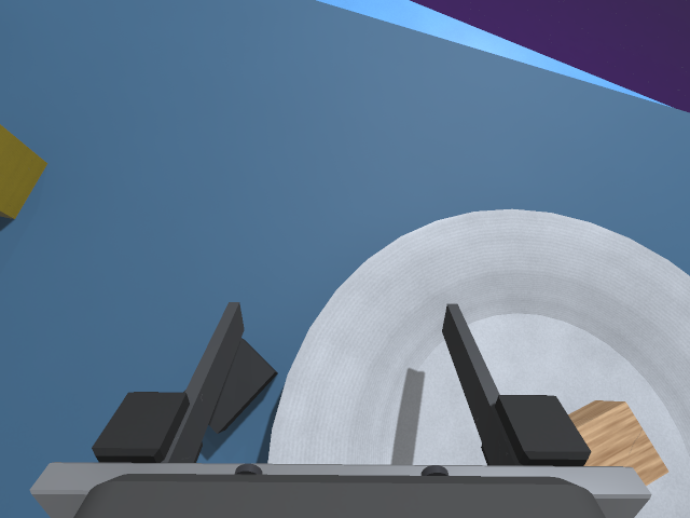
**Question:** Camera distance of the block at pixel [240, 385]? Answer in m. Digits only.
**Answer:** 0.122

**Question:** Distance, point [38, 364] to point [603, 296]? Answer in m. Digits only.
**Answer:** 0.226

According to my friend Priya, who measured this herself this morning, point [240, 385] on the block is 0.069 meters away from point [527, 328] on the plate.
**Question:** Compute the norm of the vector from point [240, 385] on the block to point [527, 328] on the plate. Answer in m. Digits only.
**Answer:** 0.069

